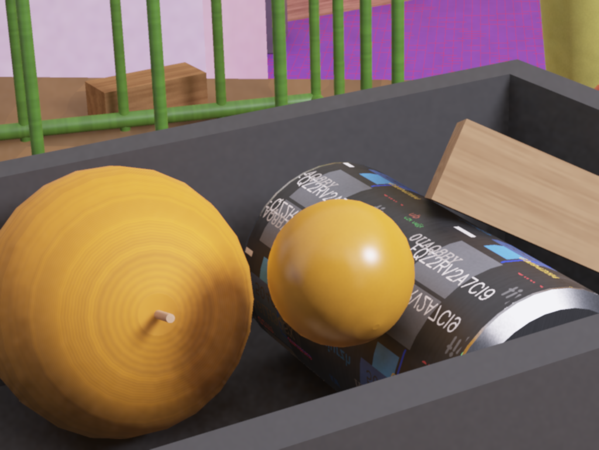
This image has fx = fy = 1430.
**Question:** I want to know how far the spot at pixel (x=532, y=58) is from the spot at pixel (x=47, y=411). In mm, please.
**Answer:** roughly 3000 millimetres

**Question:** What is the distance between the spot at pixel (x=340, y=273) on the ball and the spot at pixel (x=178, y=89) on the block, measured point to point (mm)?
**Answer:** roughly 386 millimetres

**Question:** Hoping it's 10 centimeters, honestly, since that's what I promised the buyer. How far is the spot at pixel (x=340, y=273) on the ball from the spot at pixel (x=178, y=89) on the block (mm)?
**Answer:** roughly 386 millimetres

